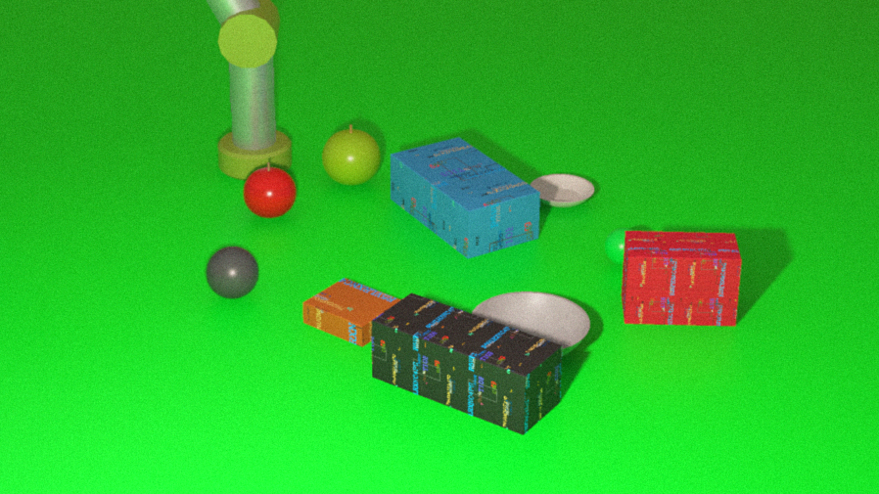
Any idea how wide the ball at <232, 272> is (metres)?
0.05m.
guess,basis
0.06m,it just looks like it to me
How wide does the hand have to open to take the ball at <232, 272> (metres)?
0.05m.
